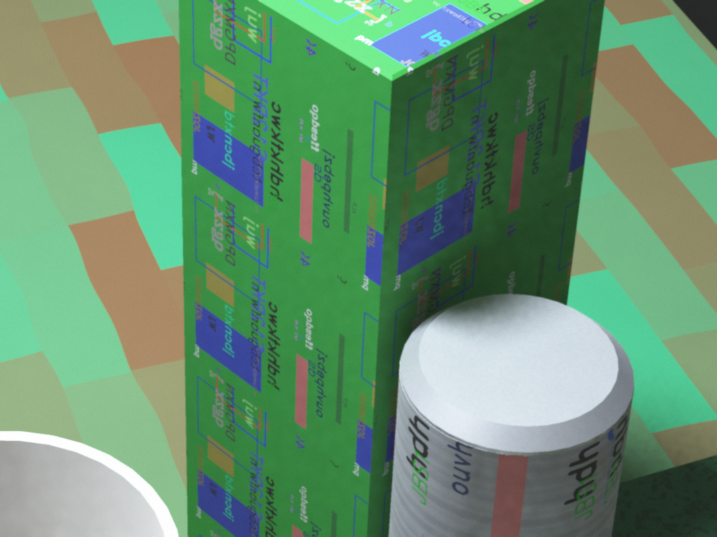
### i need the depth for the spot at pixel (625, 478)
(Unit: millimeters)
664 millimeters.

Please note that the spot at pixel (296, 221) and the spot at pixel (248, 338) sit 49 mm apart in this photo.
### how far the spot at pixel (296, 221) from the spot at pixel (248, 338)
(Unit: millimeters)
49 millimeters.

